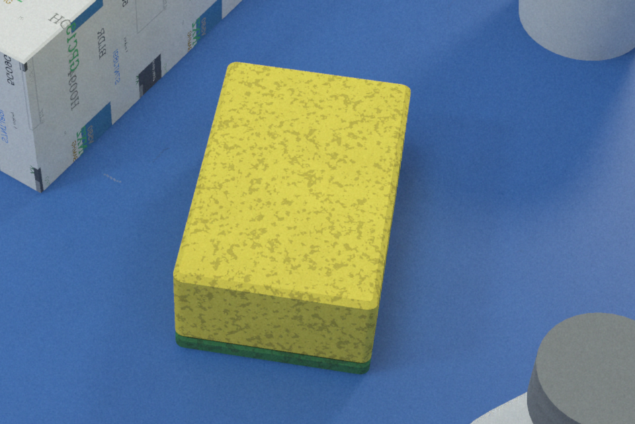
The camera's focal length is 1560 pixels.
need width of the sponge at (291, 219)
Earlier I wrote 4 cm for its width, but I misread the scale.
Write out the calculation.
Distance ≈ 53.2 cm
Opposite edges: (192, 200), (389, 231)
Apparent span = √((389 − 192)² + (231 − 200)²) = 199 px
Physical span = distance × apparent span / focal length = 53.2 × 199 / 1560 = 6.8 cm
